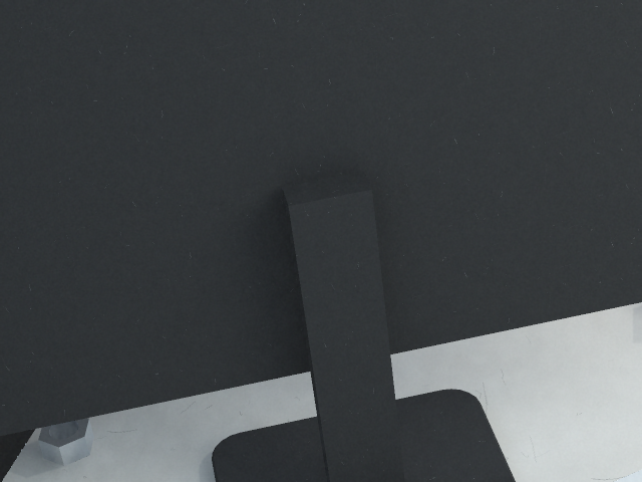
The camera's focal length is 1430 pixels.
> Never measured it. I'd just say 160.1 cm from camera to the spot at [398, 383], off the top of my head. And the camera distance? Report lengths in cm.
119.7 cm
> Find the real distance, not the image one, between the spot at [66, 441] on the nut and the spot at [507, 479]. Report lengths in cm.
35.4 cm
